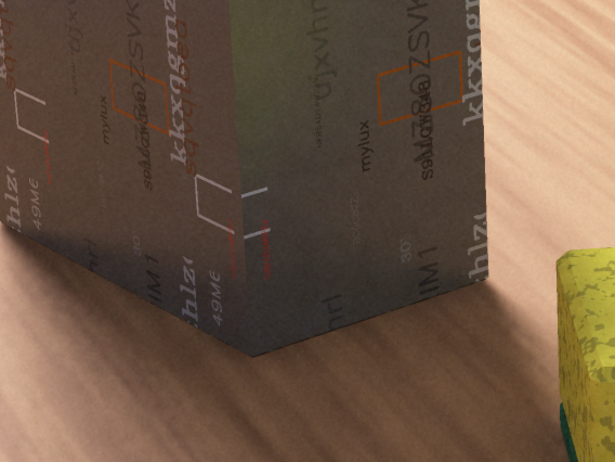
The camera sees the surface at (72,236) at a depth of 0.68 meters.
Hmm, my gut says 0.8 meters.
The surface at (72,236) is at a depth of 0.68 meters.
